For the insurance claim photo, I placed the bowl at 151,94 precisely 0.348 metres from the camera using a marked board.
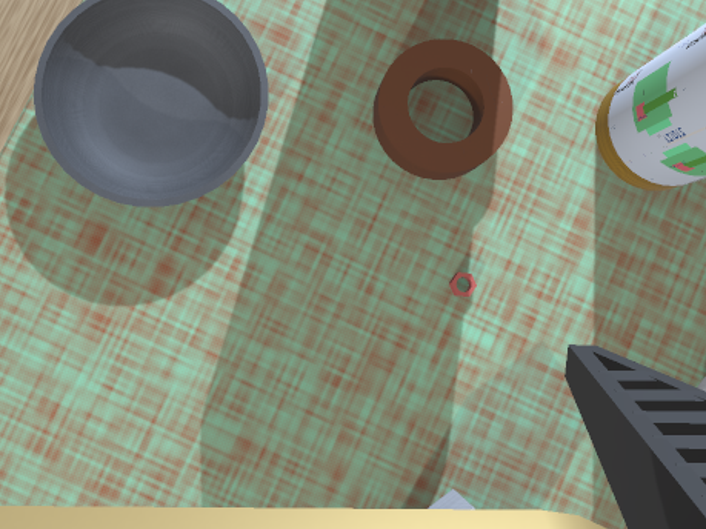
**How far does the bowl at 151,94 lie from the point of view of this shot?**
0.348 metres

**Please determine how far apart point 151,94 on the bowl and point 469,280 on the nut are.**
Around 0.152 metres

